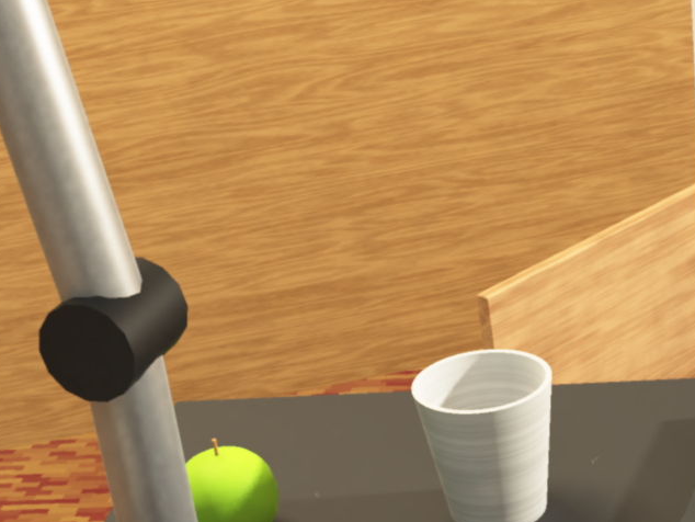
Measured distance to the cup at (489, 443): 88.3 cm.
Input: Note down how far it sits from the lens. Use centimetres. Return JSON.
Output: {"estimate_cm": 88.3}
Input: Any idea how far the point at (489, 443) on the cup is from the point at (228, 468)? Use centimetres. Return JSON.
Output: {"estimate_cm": 13.3}
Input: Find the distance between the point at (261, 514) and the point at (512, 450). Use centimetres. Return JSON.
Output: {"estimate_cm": 13.2}
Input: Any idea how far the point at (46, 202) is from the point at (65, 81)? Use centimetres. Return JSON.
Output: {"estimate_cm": 5.1}
